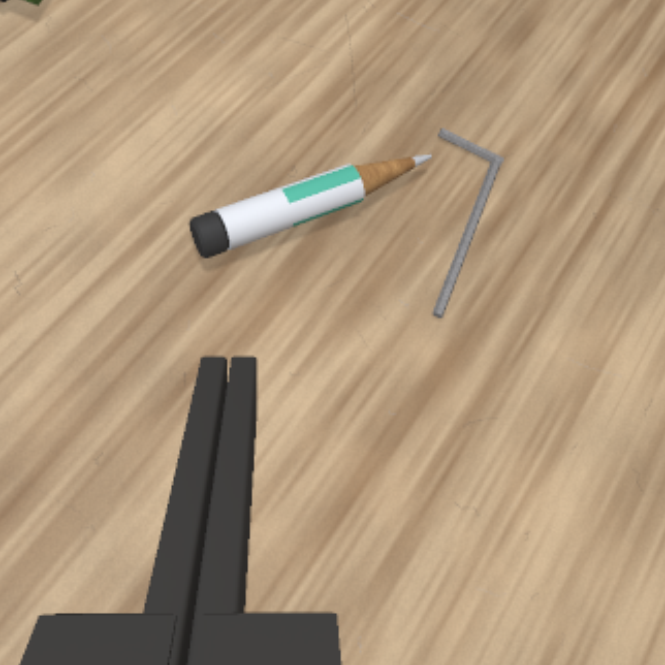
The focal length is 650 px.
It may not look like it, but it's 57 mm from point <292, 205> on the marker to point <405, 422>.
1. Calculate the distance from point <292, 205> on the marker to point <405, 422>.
I get 57 mm.
